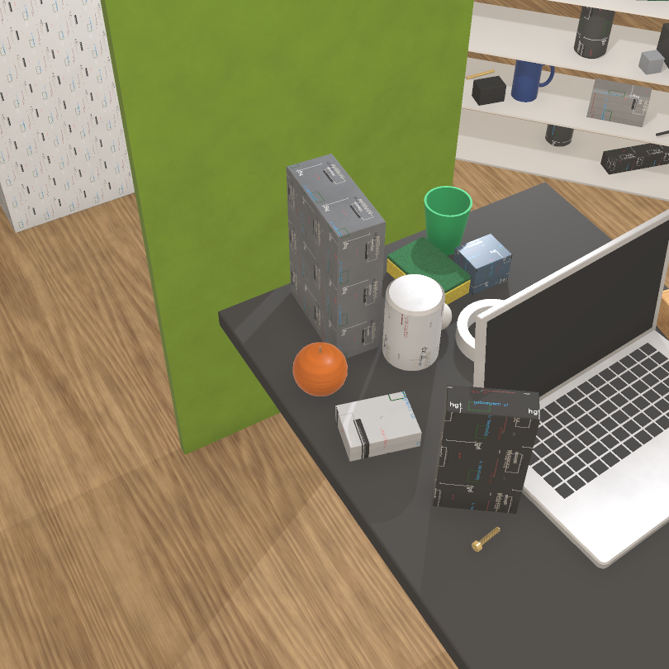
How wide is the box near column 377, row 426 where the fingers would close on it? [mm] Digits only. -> 94
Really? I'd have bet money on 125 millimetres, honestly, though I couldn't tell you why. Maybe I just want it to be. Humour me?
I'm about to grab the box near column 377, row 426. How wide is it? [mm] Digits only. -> 94
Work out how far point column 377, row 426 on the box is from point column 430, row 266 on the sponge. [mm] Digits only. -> 289
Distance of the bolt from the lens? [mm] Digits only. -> 1110
